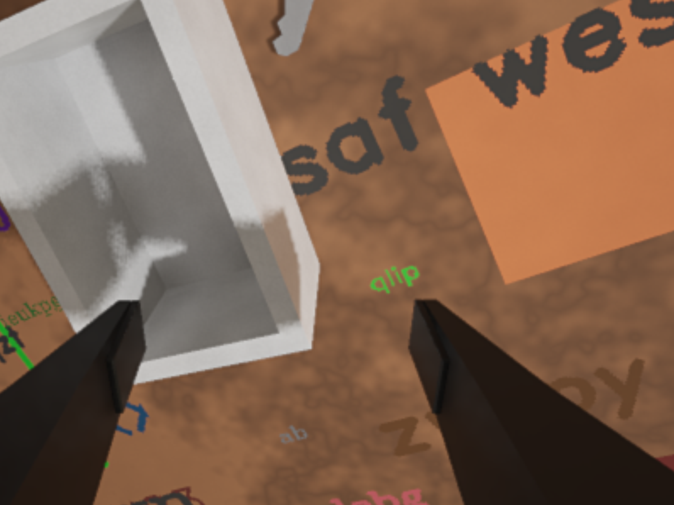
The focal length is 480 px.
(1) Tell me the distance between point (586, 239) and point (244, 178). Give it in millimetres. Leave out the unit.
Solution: 122
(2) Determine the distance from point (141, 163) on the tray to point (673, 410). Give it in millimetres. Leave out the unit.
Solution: 219
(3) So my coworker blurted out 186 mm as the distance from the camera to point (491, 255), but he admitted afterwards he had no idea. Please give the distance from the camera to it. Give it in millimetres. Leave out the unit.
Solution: 181
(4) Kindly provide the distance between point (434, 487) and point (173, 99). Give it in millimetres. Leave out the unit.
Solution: 200
